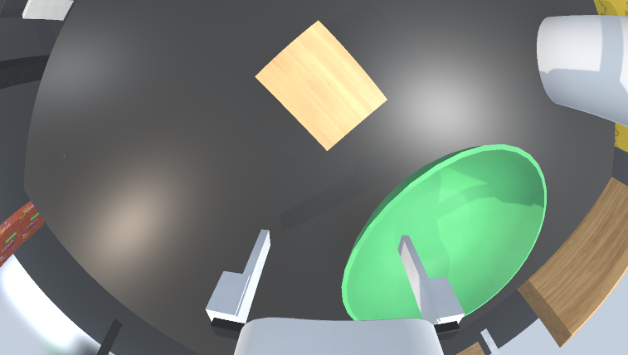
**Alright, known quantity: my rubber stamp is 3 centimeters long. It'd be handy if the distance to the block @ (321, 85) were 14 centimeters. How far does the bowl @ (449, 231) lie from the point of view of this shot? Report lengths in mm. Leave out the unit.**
175

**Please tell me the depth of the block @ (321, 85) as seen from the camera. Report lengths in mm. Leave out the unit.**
111

